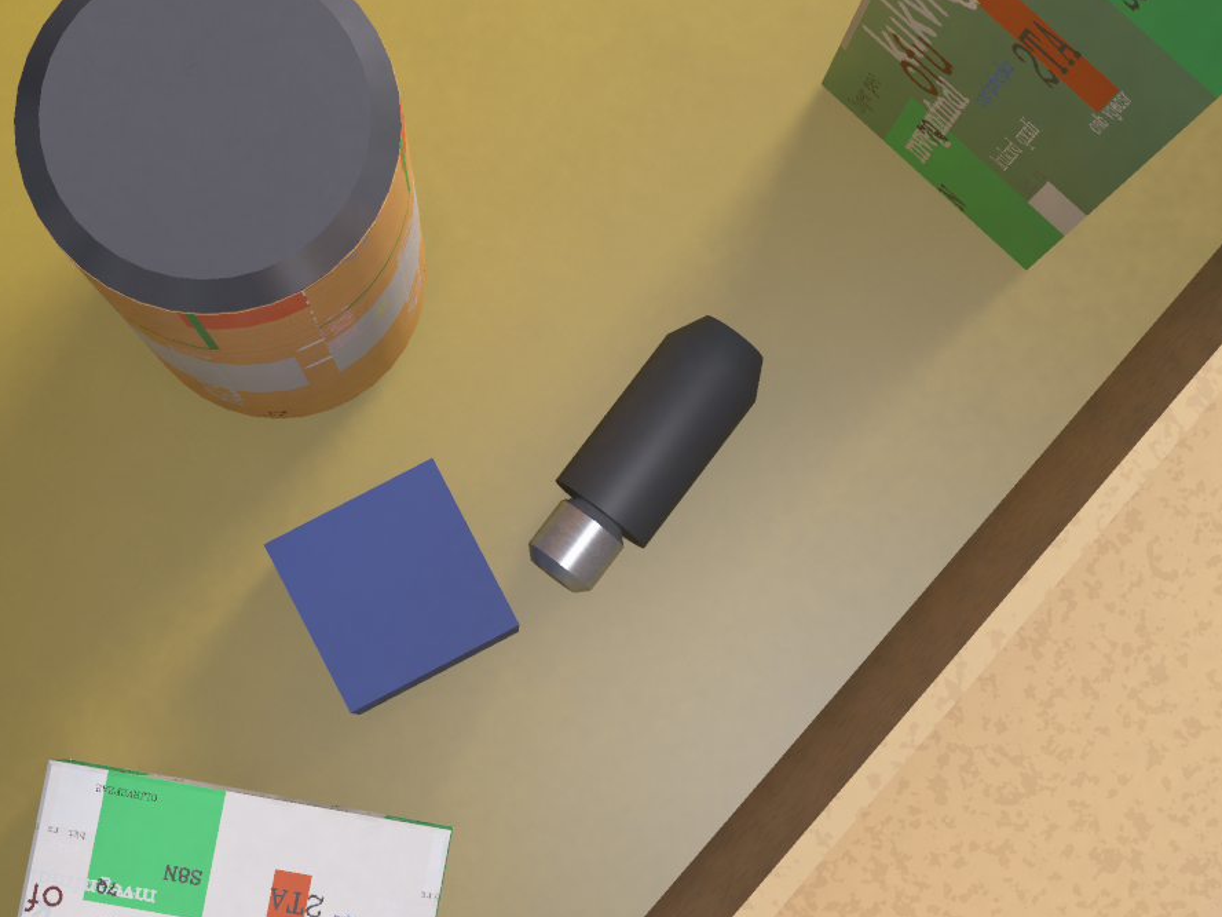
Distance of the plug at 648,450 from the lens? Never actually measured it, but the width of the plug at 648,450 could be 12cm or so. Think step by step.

Real size: about 2.0 cm
Opposite edges: (600, 421), (688, 488)
Size in the image = sqrt((688 - 600)^2 + (488 - 421)^2) = 111 px
Focal length: about 2810 px
Distance from the camera = focal length * real size / size in the image = 2810 * 2.0 / 111 = 50.6 cm
